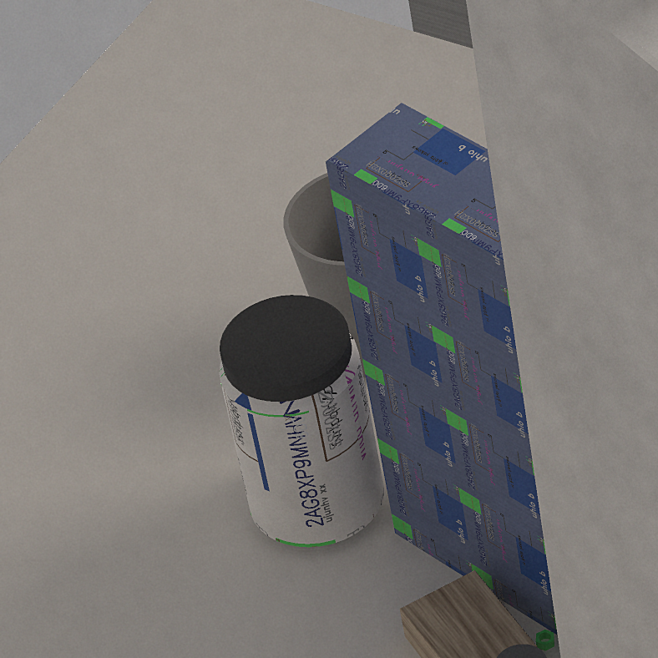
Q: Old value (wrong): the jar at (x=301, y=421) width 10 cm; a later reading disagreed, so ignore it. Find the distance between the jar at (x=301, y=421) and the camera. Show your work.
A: Physical size ≈ 7.4 cm
Edges: (233, 434), (368, 407)
Apparent size = √((368 - 233)² + (434 - 407)²) = 138 px
Focal length ≈ 3580 px
Distance from the camera = focal length × physical size / apparent size = 3580 × 7.4 / 138 = 192.0 cm
